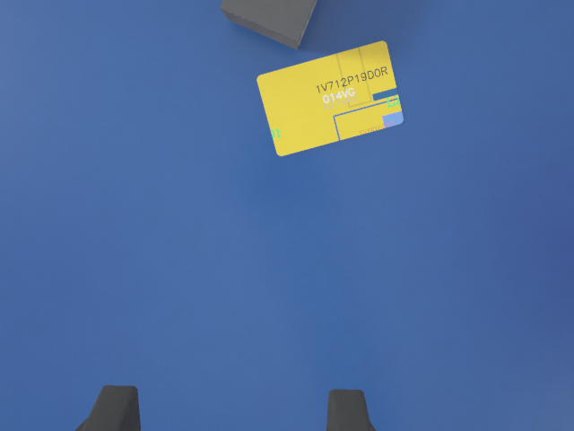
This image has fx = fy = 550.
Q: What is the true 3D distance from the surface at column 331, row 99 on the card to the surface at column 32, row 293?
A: about 247 mm
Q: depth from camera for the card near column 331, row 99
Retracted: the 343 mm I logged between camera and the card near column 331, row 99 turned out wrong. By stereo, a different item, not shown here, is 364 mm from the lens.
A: about 357 mm
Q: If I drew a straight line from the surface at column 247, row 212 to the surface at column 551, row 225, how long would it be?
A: about 207 mm
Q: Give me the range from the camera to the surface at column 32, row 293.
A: about 386 mm
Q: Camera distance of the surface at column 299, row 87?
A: about 356 mm
